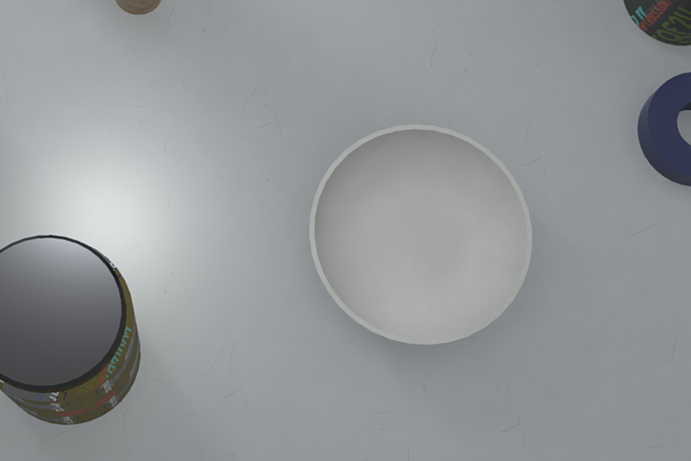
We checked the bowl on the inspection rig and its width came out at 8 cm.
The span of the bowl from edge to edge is 8 cm.
